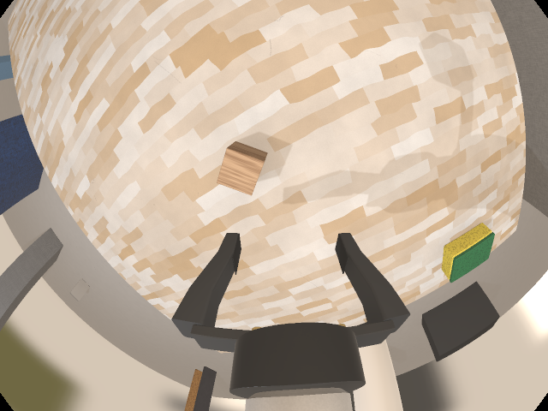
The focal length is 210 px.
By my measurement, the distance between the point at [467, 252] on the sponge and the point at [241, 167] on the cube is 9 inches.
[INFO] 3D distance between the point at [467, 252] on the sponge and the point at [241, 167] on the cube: 9 inches
